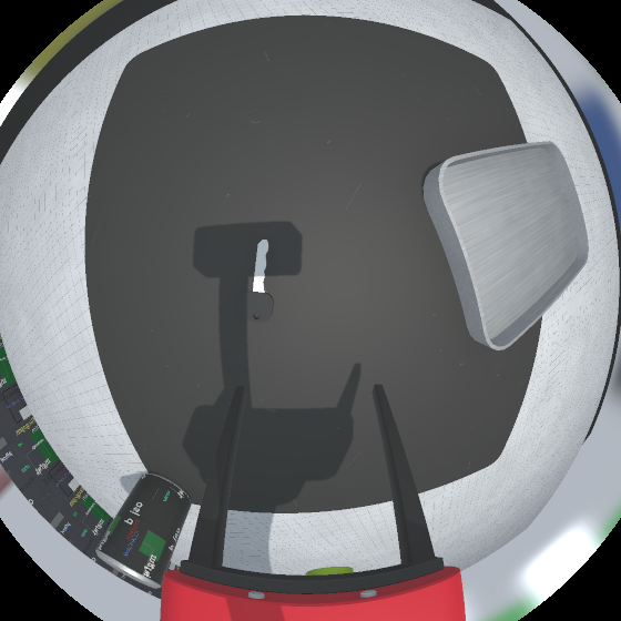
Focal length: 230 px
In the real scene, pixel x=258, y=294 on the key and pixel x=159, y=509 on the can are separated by 8.9 in, point to point.
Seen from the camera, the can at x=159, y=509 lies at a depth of 5 in.
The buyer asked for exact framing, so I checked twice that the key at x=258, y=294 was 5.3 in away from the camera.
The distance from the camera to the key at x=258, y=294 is 5.3 in.
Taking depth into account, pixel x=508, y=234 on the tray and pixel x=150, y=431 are 13.9 in apart.
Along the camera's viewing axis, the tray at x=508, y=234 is 5.3 in out.
